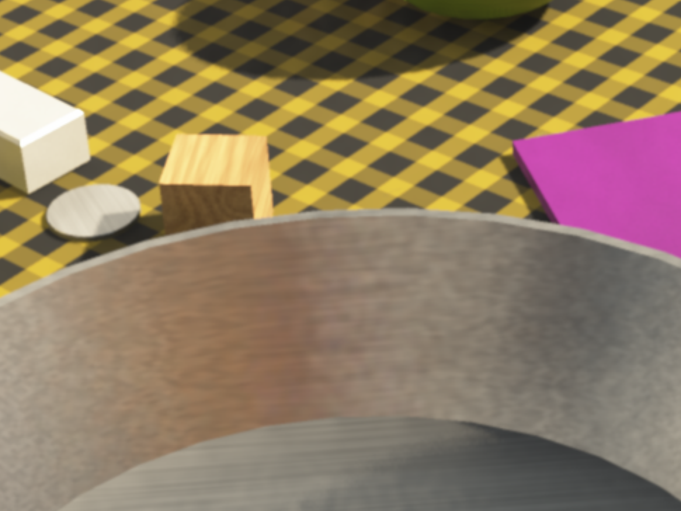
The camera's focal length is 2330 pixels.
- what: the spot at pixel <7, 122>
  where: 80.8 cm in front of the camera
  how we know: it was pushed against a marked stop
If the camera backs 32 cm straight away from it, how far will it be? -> 112.8 cm
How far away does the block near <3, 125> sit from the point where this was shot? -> around 80.7 cm
